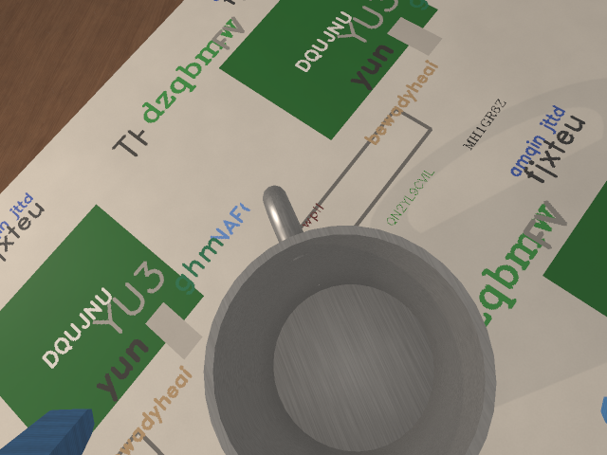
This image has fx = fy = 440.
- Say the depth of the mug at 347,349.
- 22.7cm
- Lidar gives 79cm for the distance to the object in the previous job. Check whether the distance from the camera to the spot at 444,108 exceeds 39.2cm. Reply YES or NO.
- NO
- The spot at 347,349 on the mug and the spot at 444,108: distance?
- 15.2cm
